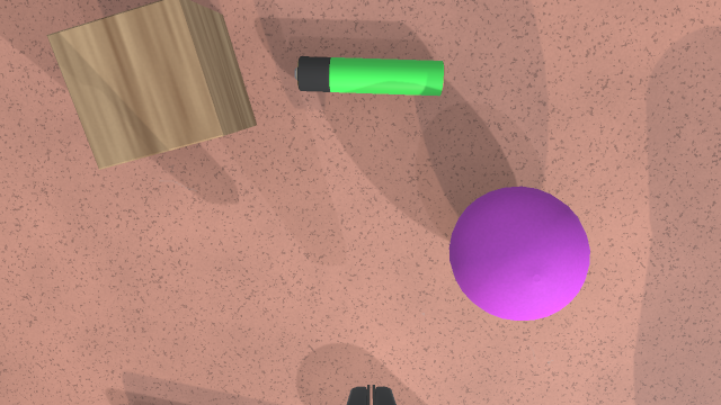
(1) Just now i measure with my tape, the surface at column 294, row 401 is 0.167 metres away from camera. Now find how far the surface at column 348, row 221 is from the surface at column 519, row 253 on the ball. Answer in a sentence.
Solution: It comes to 0.055 metres.
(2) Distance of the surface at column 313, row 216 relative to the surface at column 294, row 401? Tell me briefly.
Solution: Straight line: 0.066 metres.
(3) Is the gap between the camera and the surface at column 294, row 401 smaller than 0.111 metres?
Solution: No
